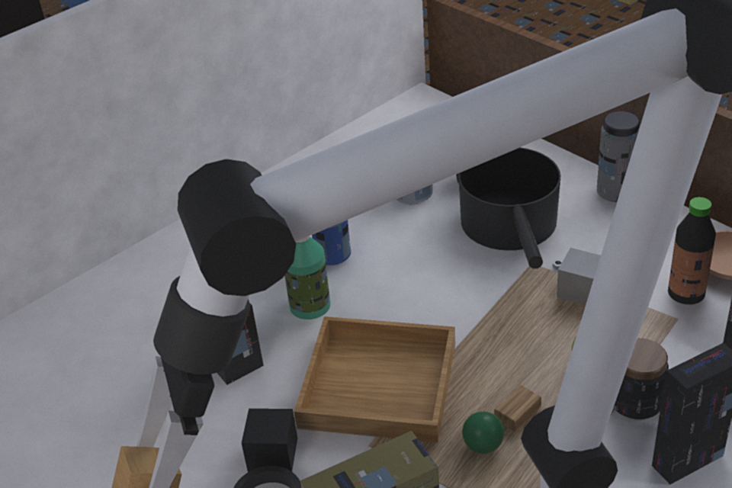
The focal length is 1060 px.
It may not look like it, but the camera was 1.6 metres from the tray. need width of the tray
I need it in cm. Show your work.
Depth = 160.0 cm (as stated)
Edges: (306, 370), (448, 384)
Apparent size = √((448 − 306)² + (384 − 370)²) = 143 px
Physical size = depth × apparent size ÷ focal length = 160.0 × 143 ÷ 1060 = 21.6 cm
